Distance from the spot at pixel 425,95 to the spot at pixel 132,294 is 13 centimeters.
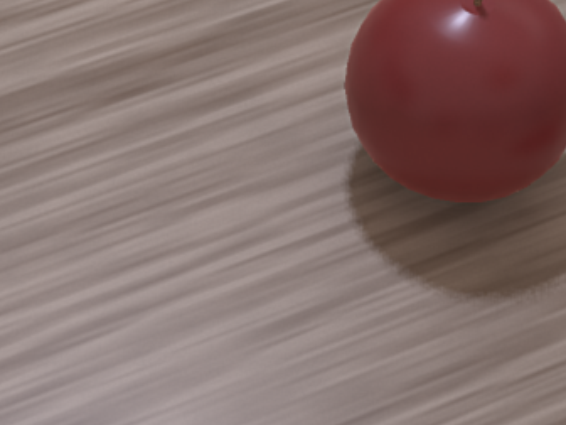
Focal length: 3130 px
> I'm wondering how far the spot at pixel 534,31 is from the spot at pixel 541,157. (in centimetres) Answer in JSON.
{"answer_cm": 5}
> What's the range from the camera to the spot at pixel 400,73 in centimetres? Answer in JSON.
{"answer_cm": 114}
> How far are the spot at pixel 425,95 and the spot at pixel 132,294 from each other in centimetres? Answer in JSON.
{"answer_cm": 13}
